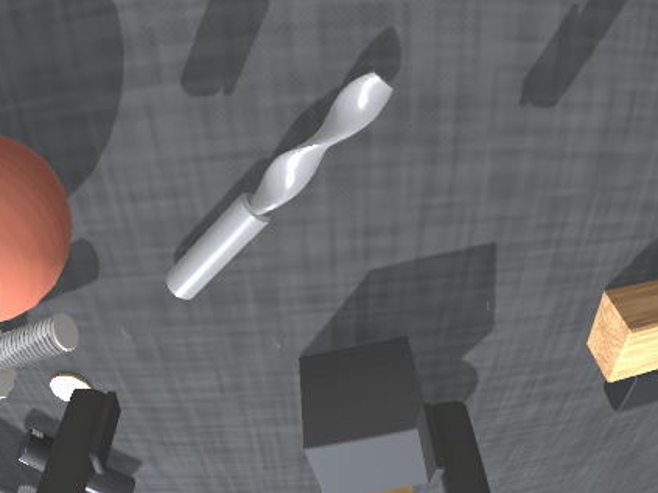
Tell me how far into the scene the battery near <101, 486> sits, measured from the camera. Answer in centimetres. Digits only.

25.3

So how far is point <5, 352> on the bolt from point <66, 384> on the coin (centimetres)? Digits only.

5.4

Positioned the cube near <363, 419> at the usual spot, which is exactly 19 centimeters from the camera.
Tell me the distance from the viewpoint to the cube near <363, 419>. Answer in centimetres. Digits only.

19

